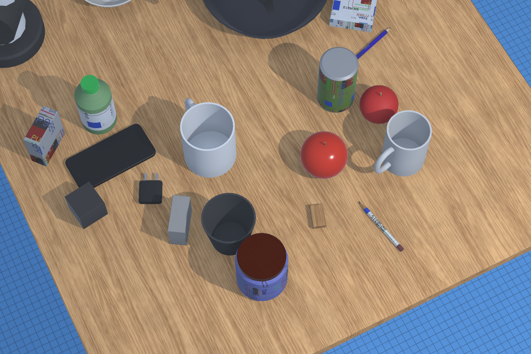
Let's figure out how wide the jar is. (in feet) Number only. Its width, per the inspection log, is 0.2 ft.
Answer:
0.2
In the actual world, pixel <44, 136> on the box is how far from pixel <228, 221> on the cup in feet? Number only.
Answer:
0.8
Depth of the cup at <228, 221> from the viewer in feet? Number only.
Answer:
4.9
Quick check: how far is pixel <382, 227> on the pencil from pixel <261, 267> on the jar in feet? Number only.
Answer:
0.6
